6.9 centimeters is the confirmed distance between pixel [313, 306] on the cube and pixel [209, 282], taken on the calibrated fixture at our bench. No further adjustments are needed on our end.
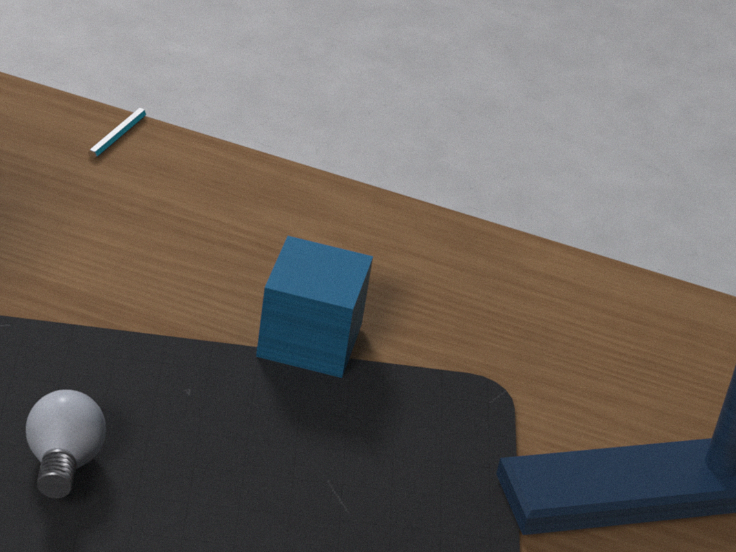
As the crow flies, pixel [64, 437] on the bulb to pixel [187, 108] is 135.6 centimeters.
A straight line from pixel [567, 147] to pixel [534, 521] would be 137.8 centimeters long.
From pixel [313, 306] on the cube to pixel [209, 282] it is 6.9 centimeters.
